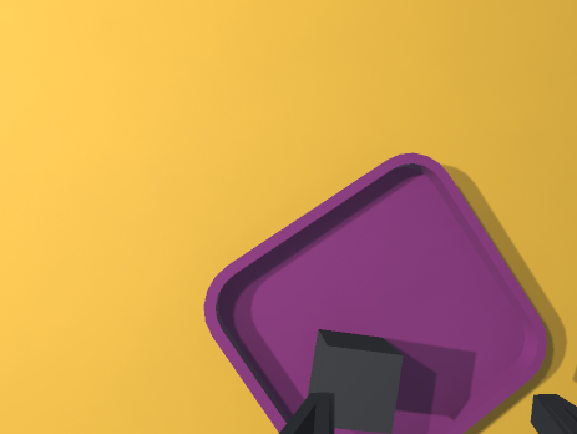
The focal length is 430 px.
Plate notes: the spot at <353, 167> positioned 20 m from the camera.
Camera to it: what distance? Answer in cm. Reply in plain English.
That 20 m doesn't fit this picture. I'd estimate 20.2cm.
